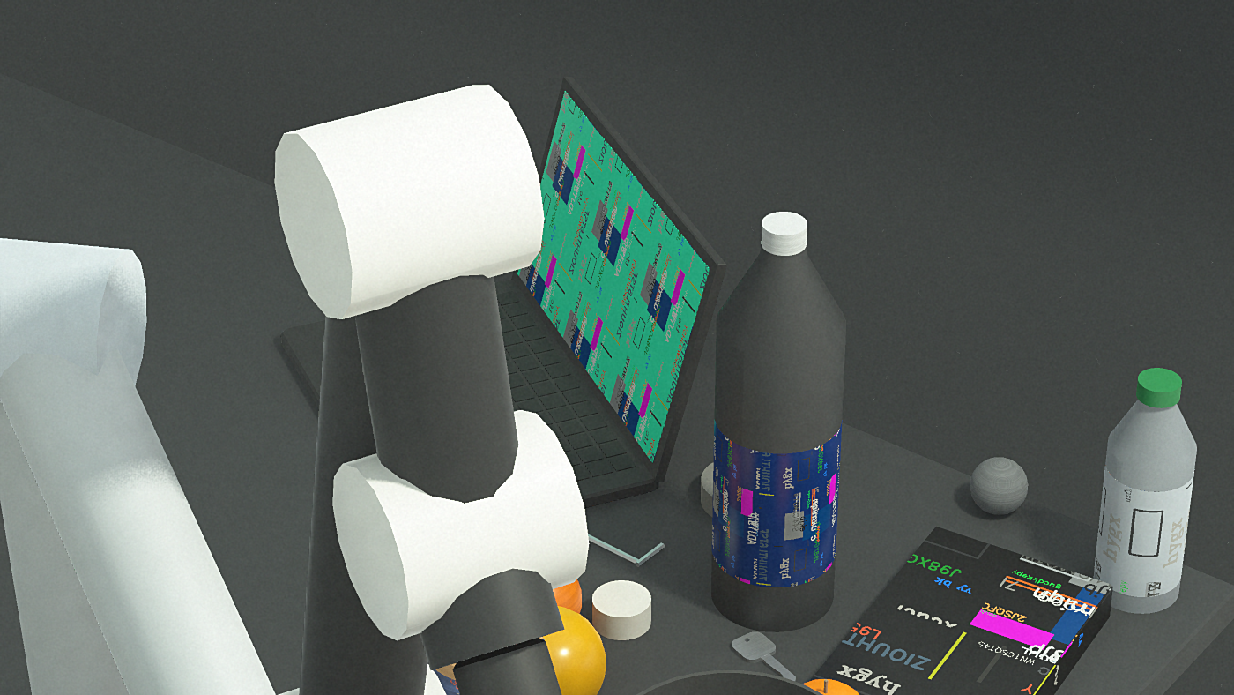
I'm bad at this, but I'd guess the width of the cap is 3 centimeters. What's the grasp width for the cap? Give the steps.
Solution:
Distance ~ 217.4 cm
Opposite edges: (592, 610), (650, 610)
Size in the image = 650 - 592 = 58 px
Focal length ~ 3100 px
Actual size = distance * size in the image / focal length = 217.4 * 58 / 3100 = 4.1 cm
